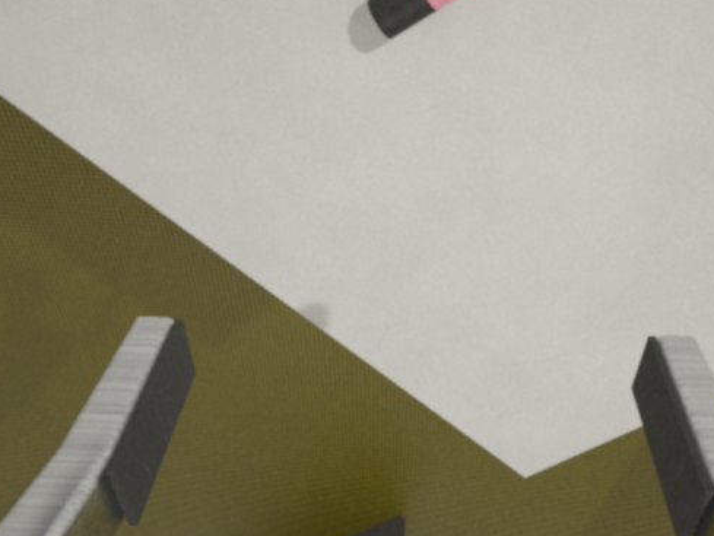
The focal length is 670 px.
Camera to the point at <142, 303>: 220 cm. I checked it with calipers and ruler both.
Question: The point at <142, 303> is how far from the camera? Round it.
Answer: 220 cm

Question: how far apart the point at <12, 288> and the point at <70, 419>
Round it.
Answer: 67 cm

